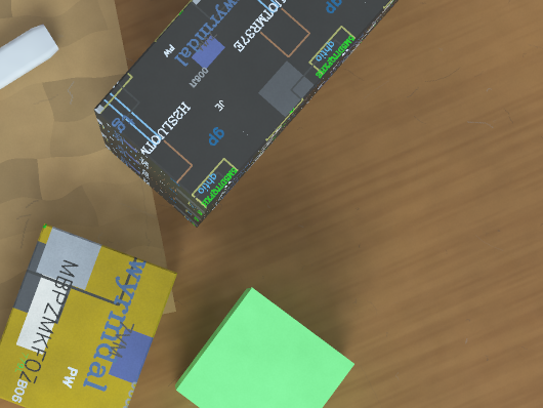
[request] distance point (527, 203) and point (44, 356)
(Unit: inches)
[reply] 9.8
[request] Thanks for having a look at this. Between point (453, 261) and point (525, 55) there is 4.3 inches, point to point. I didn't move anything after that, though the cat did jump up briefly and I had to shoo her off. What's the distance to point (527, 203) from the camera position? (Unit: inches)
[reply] 40.8
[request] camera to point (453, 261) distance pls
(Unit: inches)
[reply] 40.6
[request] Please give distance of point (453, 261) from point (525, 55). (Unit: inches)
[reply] 4.3
